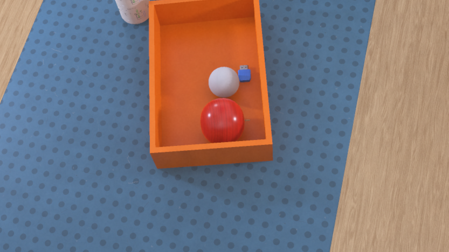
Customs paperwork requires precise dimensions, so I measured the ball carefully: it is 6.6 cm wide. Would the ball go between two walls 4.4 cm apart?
No
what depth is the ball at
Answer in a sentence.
The ball has a depth from the camera of 147.9 cm.
